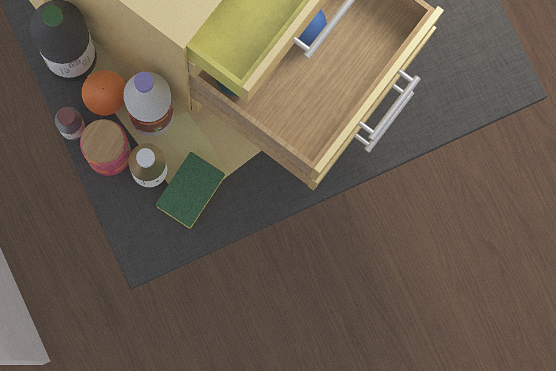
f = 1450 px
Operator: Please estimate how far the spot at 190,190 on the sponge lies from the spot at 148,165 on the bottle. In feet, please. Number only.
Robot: 0.5
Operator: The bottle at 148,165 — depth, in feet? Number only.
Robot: 7.7
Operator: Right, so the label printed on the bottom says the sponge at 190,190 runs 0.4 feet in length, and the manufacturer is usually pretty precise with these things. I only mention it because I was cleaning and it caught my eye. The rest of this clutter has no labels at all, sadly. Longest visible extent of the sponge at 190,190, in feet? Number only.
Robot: 0.4
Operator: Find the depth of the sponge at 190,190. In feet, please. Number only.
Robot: 8.9
